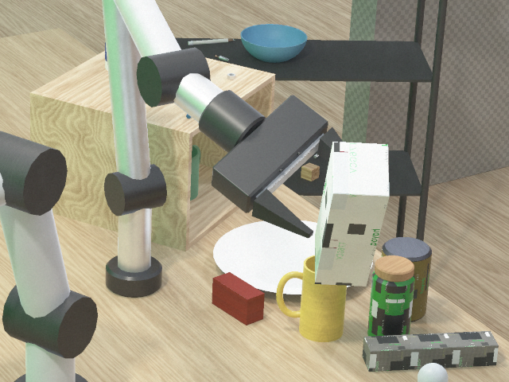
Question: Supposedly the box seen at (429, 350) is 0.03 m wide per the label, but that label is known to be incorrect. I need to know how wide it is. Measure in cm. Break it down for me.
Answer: Depth: about 248.5 cm
Edges: (429, 333), (431, 362)
Apparent size = sqrt((431 - 429)^2 + (362 - 333)^2) = 29 px
Focal length: about 1740 px
Actual size = depth * apparent size / focal length = 248.5 * 29 / 1740 = 4.1 cm
